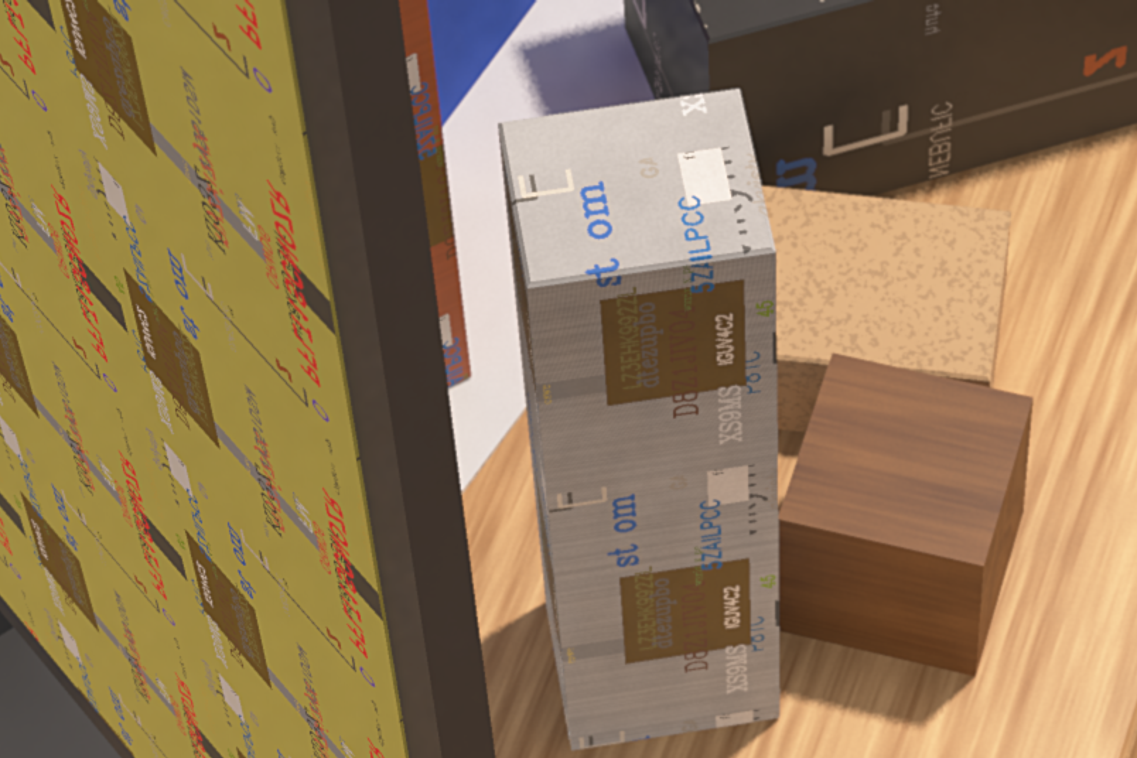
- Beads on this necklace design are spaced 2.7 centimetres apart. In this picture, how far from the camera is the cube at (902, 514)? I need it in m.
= 0.847
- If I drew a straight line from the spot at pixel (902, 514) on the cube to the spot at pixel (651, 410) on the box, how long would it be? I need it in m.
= 0.098
